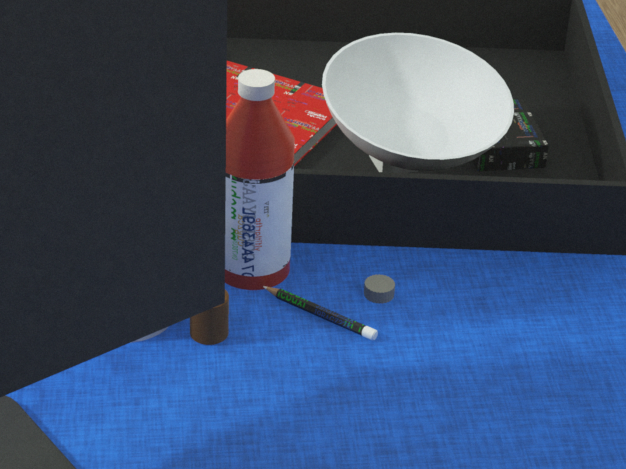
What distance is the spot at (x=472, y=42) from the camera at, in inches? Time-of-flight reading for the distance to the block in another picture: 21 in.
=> Roughly 67 in
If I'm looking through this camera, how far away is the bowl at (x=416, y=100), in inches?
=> Roughly 58.8 in
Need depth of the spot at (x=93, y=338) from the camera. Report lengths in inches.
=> Roughly 43.4 in
